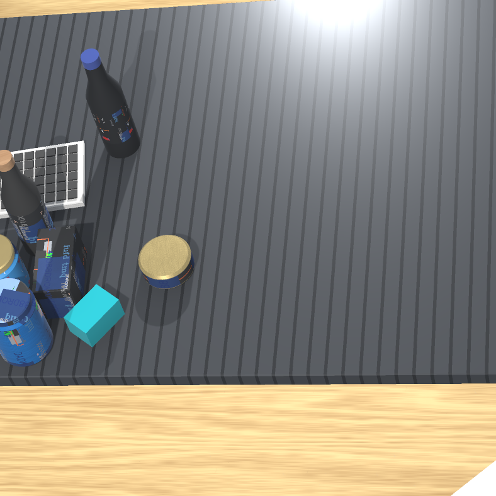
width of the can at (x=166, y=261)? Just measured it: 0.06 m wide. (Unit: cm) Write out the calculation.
True size: about 6.0 cm (your figure)
No estimate is needed, so the answer is 6.0 cm.
